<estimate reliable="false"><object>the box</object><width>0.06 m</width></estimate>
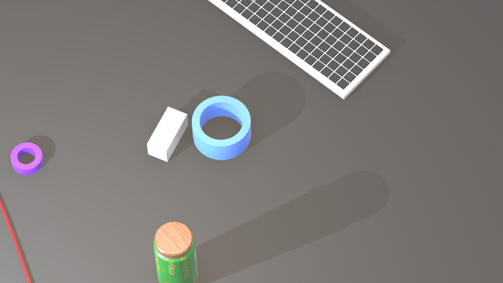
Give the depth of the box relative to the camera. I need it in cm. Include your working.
Physical span ≈ 4.8 cm
Edge pixels: (155, 127), (179, 140)
Span in pixels = √((179 - 155)² + (140 - 127)²) = 27 px
Focal length ≈ 1730 px
Distance from the camera = focal length × physical span / span in pixels = 1730 × 4.8 / 27 = 307.6 cm
